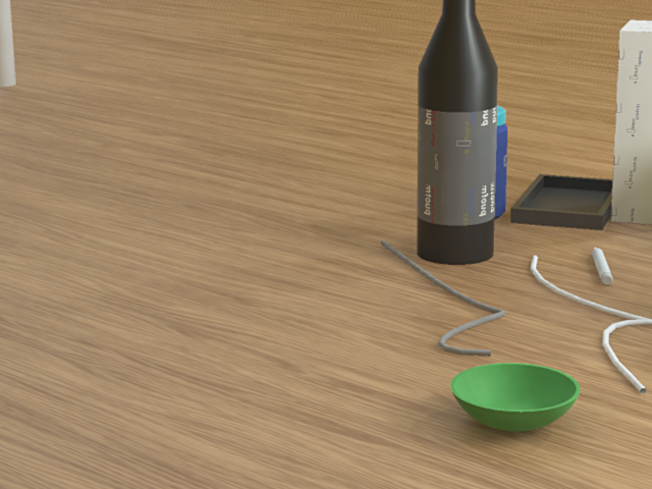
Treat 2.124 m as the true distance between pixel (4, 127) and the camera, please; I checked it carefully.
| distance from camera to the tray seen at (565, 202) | 1.723 m |
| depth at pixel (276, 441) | 1.127 m |
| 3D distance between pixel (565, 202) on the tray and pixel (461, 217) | 0.254 m |
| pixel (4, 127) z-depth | 2.124 m |
